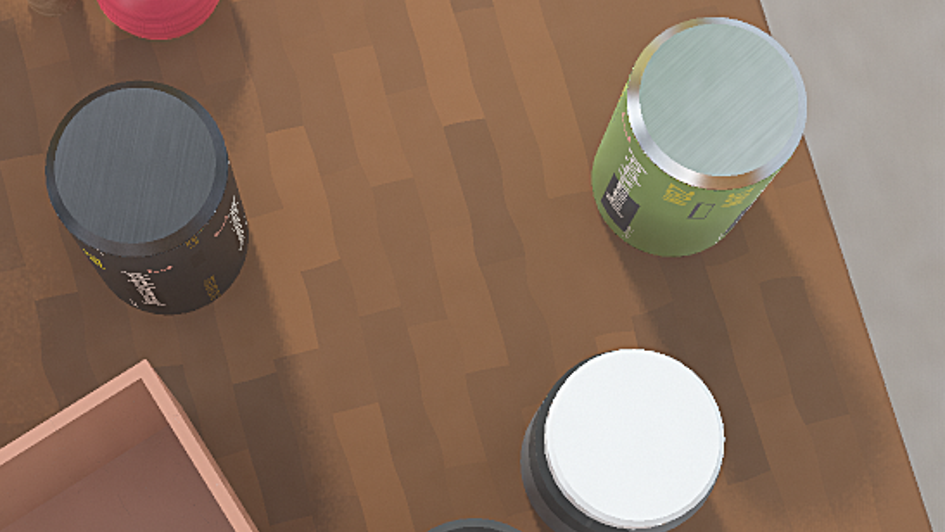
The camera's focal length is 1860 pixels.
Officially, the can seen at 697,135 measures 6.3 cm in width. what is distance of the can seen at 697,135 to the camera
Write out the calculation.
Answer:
Physical size = 6.3 cm (from the question)
Edges: (627, 81), (761, 190)
Size in pixels = √((761 − 627)² + (190 − 81)²) = 173 px
Depth = focal length × physical size / size in pixels = 1860 × 6.3 / 173 = 67.7 cm
